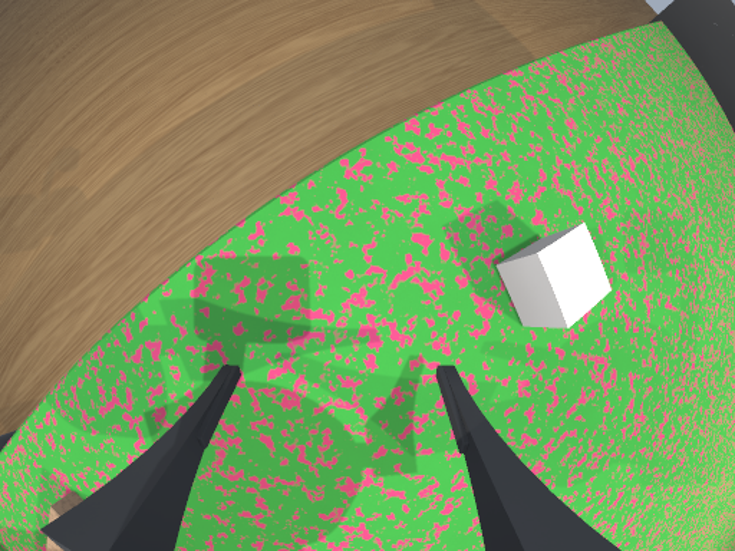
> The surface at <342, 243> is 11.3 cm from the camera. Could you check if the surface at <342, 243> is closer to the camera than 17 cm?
Yes
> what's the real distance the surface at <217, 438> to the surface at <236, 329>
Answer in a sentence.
In the real scene, the surface at <217, 438> and the surface at <236, 329> are separated by 4.2 cm, point to point.
